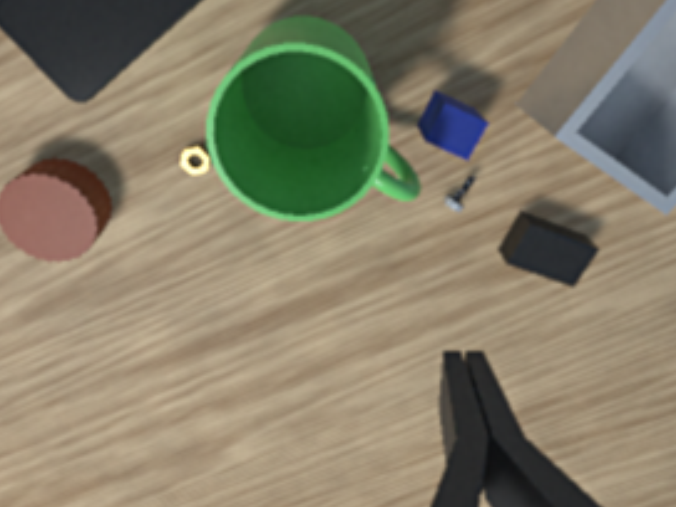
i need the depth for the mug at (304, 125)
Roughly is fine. 0.36 metres
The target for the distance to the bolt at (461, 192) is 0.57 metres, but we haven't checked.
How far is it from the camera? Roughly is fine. 0.38 metres
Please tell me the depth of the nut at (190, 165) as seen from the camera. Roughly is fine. 0.37 metres
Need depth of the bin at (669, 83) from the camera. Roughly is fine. 0.35 metres
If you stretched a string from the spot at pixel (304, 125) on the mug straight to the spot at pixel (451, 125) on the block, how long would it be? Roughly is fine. 0.09 metres
